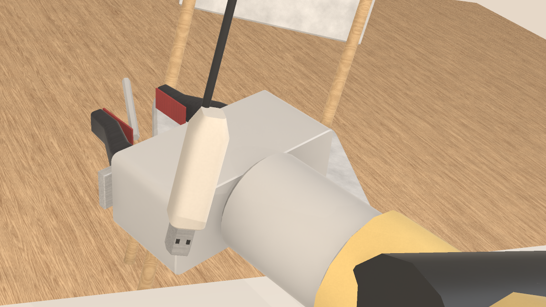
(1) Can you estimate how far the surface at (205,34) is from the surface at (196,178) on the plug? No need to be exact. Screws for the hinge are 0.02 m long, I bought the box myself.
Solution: about 3.58 m
